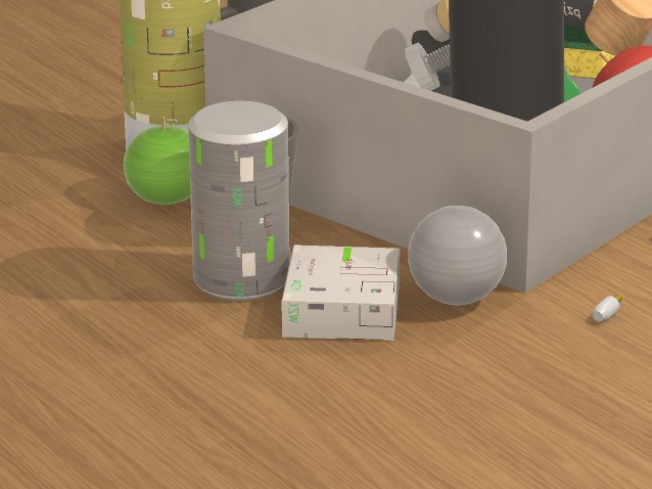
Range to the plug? Around 1.33 metres
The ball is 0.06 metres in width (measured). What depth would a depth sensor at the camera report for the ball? Around 1.21 metres
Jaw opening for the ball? 0.06 metres
